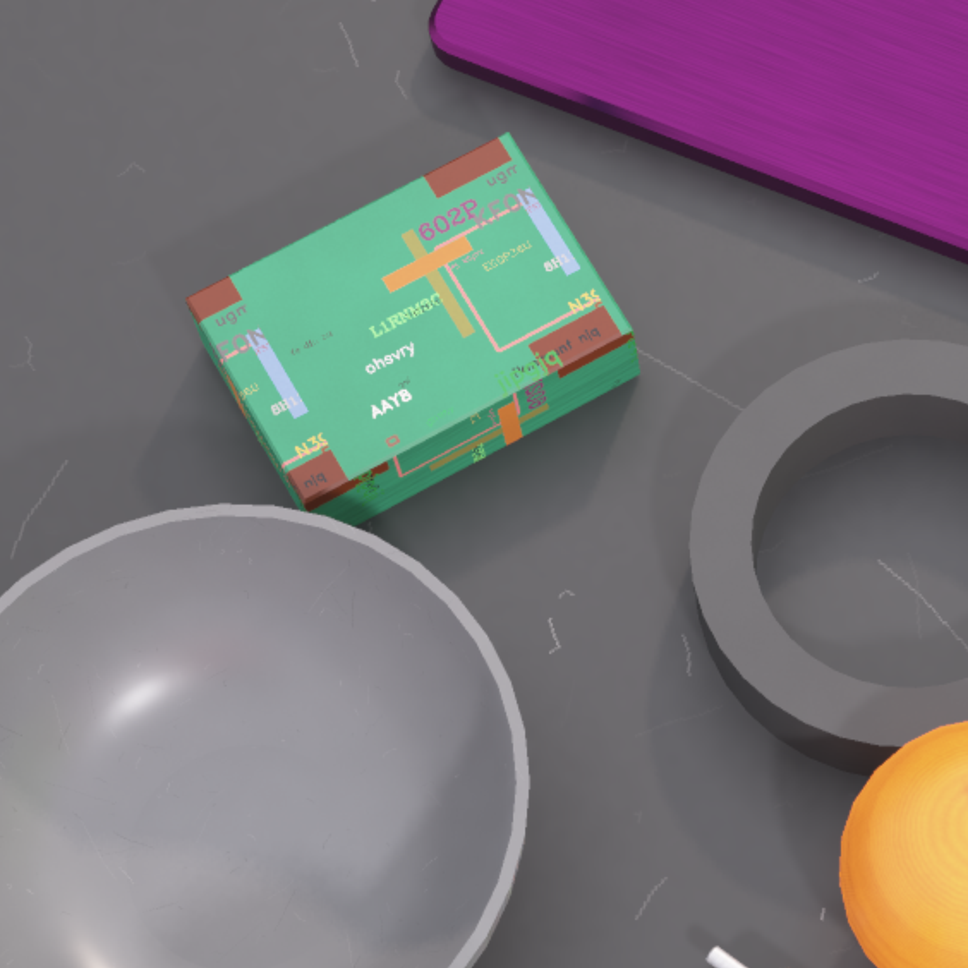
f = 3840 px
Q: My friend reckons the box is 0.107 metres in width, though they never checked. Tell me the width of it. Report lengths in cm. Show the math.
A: Distance from the camera ≈ 93.5 cm
Edges: (249, 423), (579, 247)
Apparent size = √((579 - 249)² + (423 - 247)²) = 374 px
Physical size = distance from the camera · apparent size / focal length = 93.5 · 374 / 3840 = 9.1 cm
